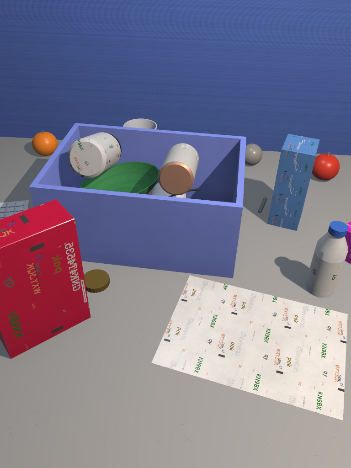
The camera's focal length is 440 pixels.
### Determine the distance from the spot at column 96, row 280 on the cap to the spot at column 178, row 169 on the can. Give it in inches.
about 10.2 inches

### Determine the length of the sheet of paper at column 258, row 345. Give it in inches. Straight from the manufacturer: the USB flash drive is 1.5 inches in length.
about 11.7 inches

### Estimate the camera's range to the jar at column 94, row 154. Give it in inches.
about 33.1 inches

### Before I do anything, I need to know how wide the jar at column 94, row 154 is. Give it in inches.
about 2.9 inches

